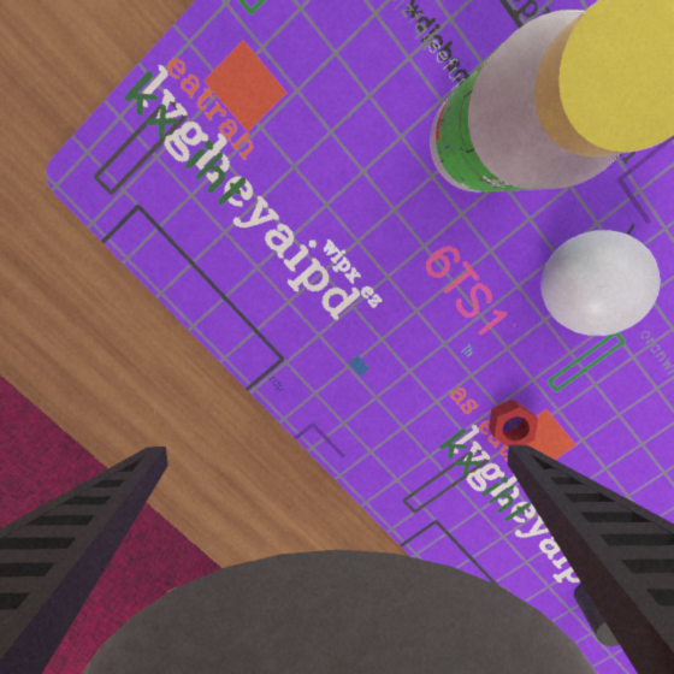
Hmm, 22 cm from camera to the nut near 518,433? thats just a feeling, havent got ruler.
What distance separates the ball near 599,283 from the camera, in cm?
In camera coordinates, the ball near 599,283 has a depth of 18.1 cm.
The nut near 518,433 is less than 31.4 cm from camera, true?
yes
